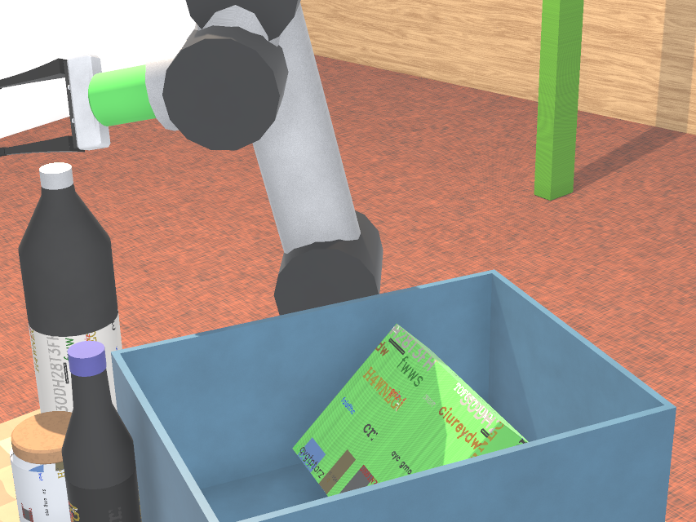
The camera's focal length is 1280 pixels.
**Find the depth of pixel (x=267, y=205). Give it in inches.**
around 144.6 in

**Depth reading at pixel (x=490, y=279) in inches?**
around 51.3 in

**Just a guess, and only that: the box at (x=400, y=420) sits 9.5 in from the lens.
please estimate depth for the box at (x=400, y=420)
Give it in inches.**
around 45.8 in

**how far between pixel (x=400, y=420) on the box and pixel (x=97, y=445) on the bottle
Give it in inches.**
around 10.9 in

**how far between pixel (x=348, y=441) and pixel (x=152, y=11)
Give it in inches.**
around 144.2 in

